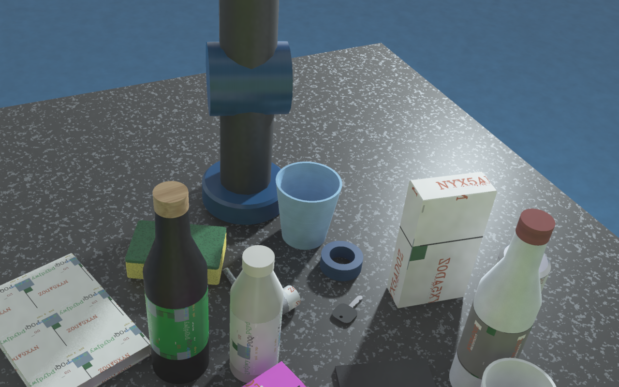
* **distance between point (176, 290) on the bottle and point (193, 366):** 117mm
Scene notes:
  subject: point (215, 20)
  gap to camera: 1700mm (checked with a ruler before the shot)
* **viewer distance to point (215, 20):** 1700mm
